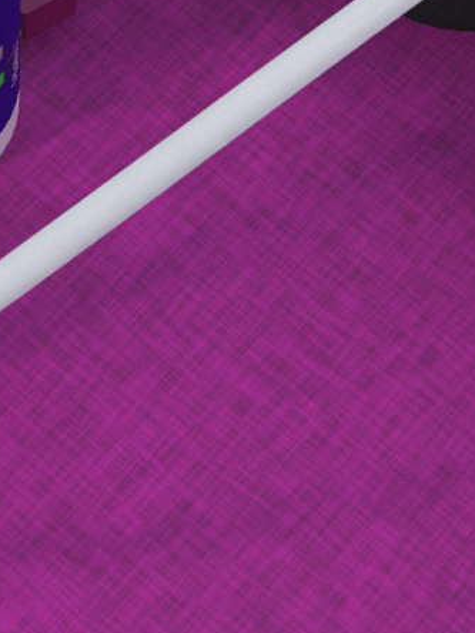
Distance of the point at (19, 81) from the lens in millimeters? Estimated at 664 mm.
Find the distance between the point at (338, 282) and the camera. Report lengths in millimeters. The camera is 671 mm from the point at (338, 282).
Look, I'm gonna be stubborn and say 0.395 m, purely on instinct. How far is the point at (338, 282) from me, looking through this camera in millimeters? Maybe 671 mm.
